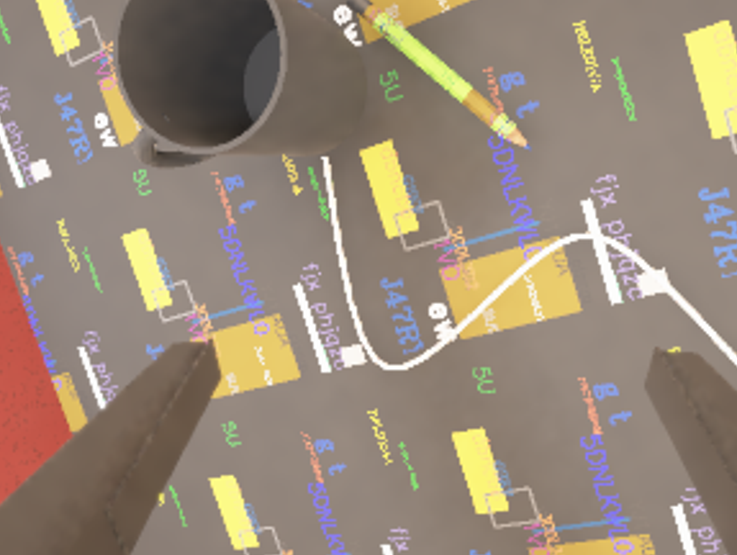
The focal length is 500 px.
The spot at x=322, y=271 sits 36.1cm from the camera.
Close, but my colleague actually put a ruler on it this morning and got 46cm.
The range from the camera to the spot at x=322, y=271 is 46cm.
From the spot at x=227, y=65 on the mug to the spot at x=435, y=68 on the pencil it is 17.1cm.
